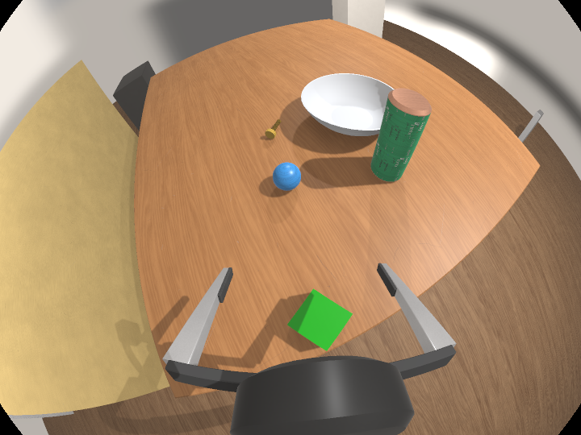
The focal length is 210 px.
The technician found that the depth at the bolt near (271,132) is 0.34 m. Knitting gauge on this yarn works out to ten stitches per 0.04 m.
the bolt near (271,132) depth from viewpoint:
0.34 m
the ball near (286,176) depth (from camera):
0.27 m
